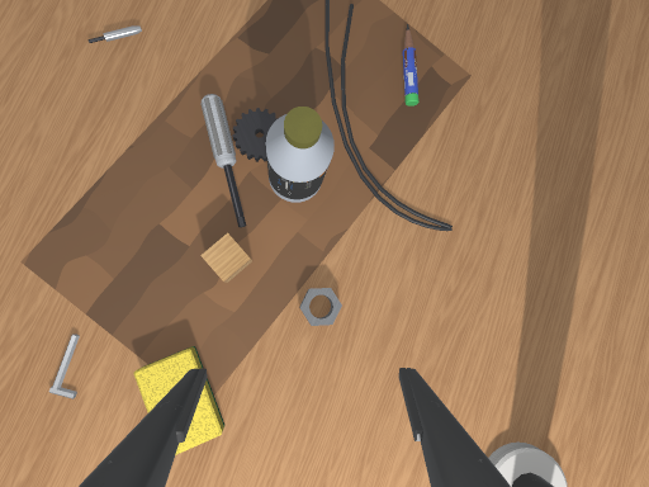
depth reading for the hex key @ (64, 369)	16.8 in
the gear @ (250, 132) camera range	18.4 in
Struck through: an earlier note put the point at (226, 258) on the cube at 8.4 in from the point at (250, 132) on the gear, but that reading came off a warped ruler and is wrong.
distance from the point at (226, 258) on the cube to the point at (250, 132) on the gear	5.6 in
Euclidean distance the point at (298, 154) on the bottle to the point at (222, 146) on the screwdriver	5.4 in
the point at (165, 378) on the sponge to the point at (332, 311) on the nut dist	7 in
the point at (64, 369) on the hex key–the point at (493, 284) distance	18.3 in
